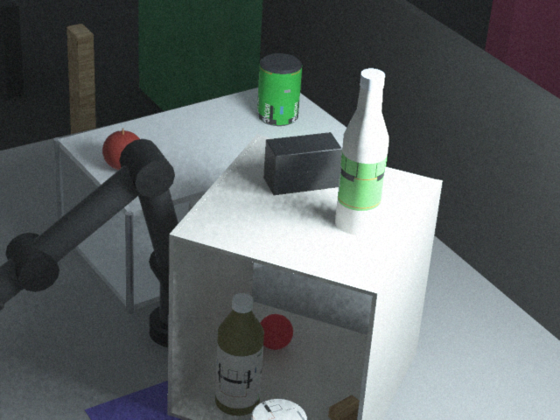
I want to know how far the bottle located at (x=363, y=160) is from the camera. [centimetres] 166 centimeters.
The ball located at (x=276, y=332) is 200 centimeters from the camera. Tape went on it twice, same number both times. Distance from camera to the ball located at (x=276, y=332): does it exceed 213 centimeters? No.
